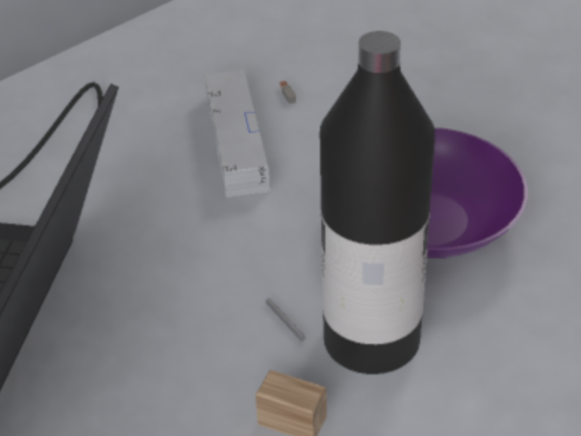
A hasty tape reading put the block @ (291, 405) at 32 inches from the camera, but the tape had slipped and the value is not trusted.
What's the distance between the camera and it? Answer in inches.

About 33.5 inches.

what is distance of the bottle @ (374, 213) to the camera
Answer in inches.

That's 31.5 inches.

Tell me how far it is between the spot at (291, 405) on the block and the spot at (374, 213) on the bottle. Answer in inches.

Close to 6.9 inches.

